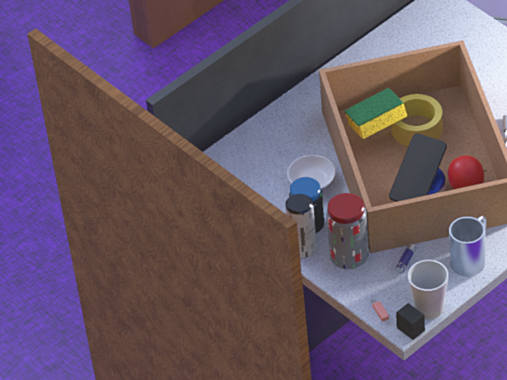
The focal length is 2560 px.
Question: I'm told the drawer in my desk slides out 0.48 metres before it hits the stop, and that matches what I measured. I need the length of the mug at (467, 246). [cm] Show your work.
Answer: Depth ≈ 489.2 cm
Edge pixels: (467, 217), (467, 276)
Apparent span = 276 - 217 = 59 px
Real span = depth · apparent span / focal length = 489.2 · 59 / 2560 = 11.3 cm
